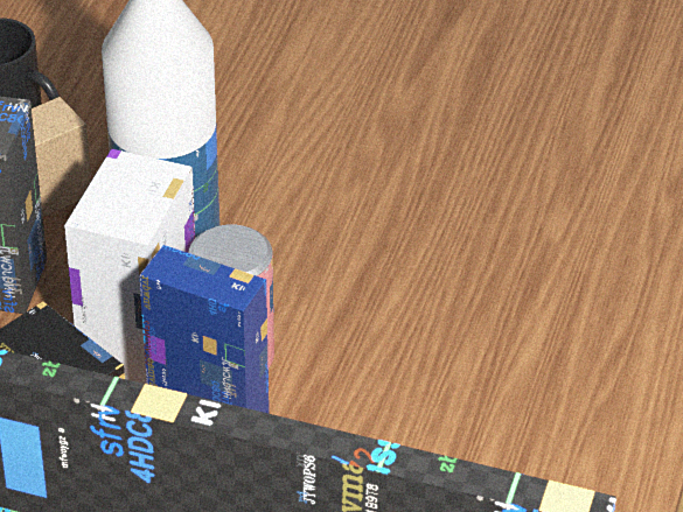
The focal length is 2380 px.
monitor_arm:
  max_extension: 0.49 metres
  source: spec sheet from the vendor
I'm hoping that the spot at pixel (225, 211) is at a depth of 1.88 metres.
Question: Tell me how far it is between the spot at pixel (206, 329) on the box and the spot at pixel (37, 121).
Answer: 0.36 metres

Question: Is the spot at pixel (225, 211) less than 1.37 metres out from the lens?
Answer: no

